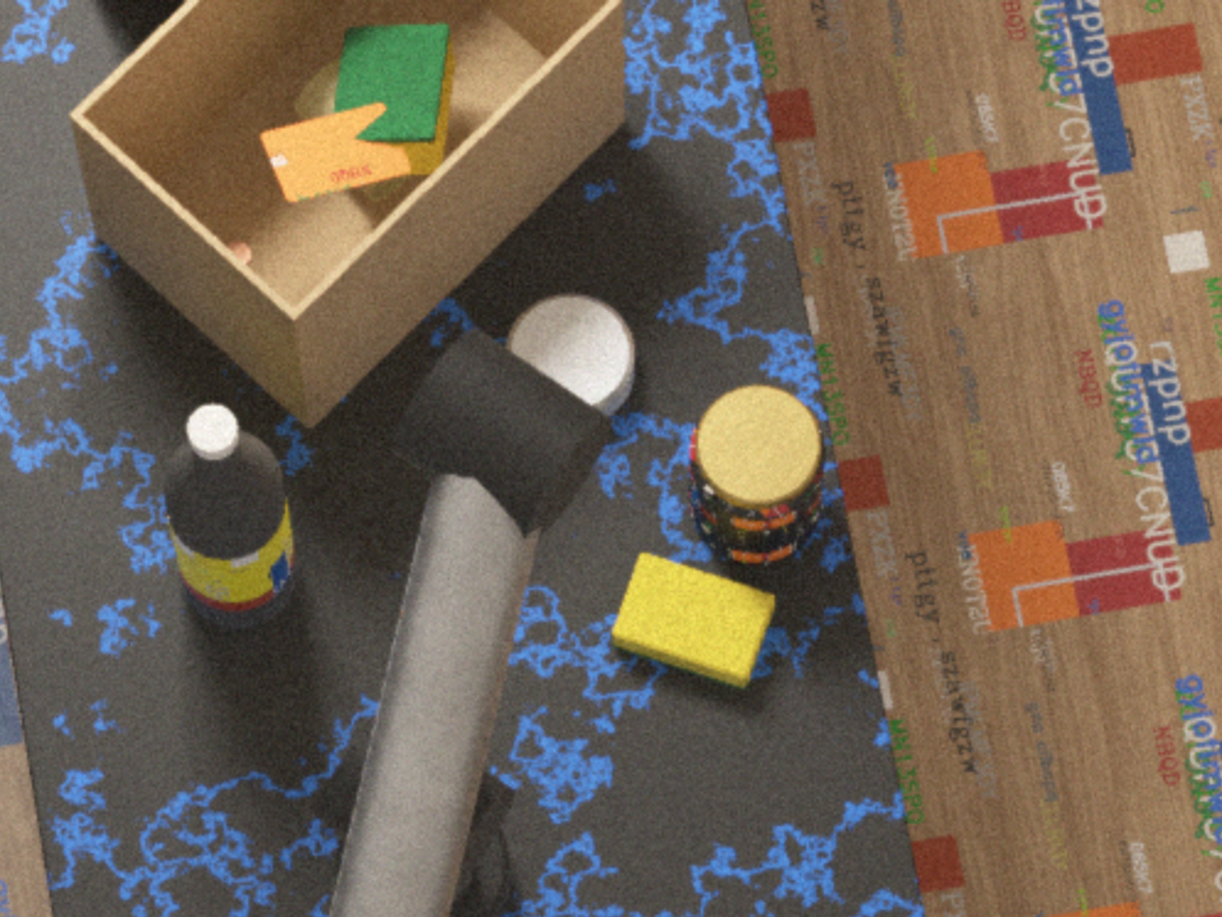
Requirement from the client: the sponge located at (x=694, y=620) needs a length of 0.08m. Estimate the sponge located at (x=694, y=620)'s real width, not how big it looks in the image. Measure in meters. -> Roughly 0.07m.
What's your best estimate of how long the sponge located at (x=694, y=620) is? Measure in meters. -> Roughly 0.09m.
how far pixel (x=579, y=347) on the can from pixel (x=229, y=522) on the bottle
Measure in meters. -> Roughly 0.32m.
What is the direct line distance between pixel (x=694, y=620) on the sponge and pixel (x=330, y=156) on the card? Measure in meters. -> Roughly 0.38m.
